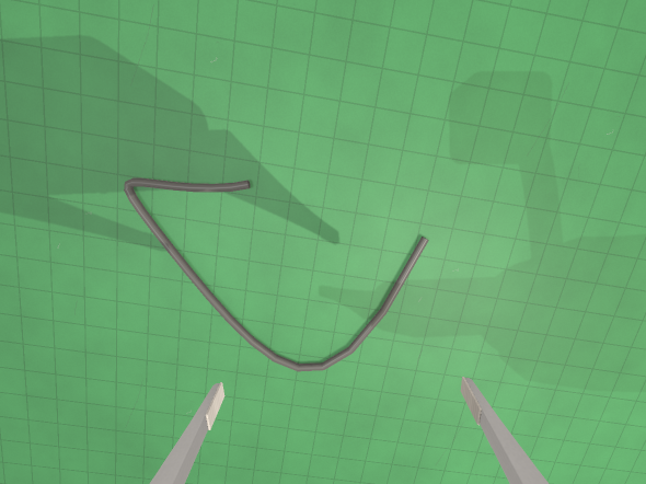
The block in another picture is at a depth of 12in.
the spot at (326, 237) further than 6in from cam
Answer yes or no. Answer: yes
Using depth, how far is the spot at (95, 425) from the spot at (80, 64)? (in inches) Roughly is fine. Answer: 9in
